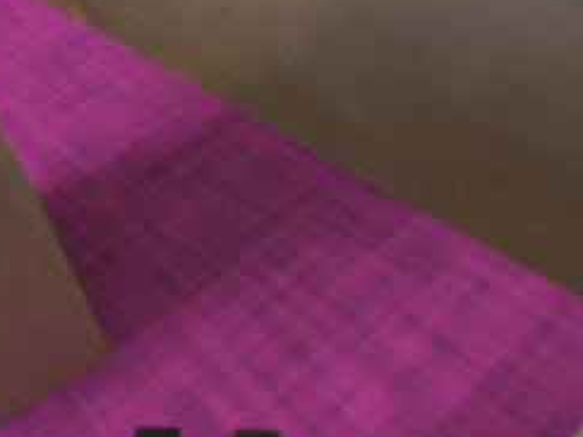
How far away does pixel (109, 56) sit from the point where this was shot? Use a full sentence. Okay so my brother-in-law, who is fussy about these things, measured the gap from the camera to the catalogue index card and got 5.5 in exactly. The camera sees pixel (109, 56) at a depth of 9.7 in.
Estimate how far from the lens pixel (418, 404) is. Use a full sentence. The camera sees pixel (418, 404) at a depth of 5.4 in.
